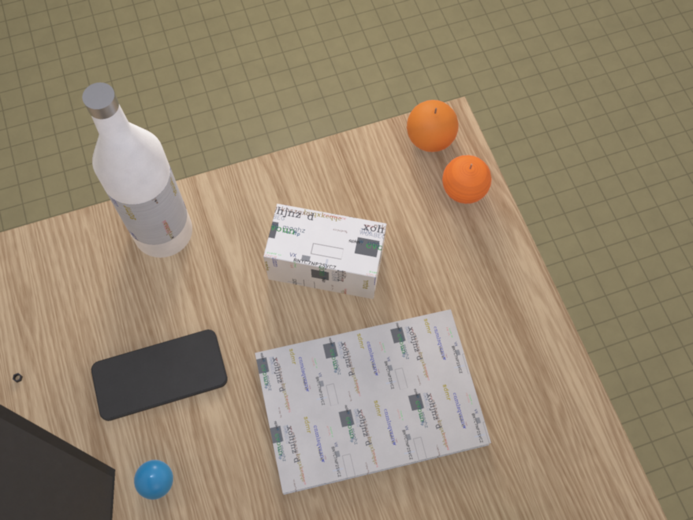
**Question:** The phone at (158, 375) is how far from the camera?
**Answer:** 37.3 inches

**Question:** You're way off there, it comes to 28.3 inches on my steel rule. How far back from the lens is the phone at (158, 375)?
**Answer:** 28.3 inches

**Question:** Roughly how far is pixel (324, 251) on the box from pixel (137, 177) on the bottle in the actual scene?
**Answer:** 6.9 inches

